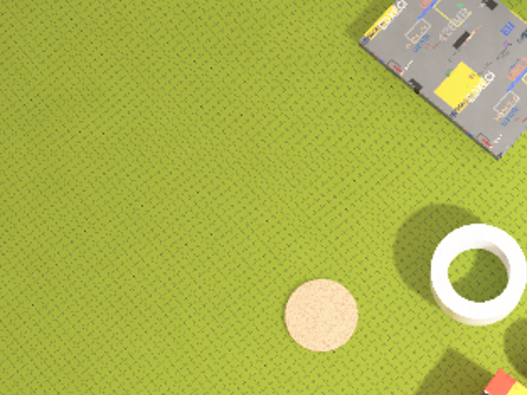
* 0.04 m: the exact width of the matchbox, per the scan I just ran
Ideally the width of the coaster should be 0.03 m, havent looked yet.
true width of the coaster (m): 0.08
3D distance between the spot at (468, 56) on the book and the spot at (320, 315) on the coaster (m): 0.37
